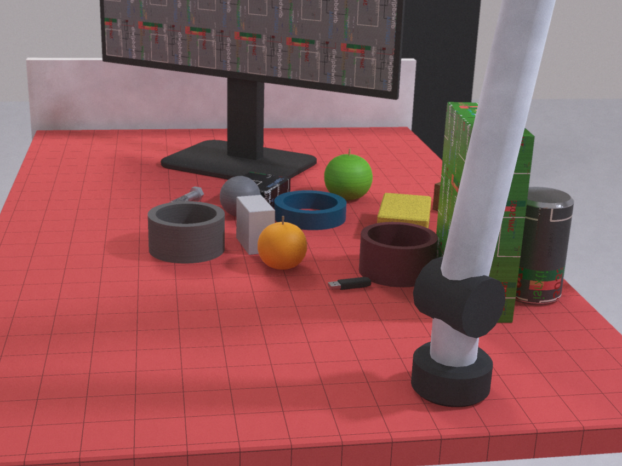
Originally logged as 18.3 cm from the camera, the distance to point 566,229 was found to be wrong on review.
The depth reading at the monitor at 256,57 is 146.7 cm.
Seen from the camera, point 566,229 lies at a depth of 103.6 cm.
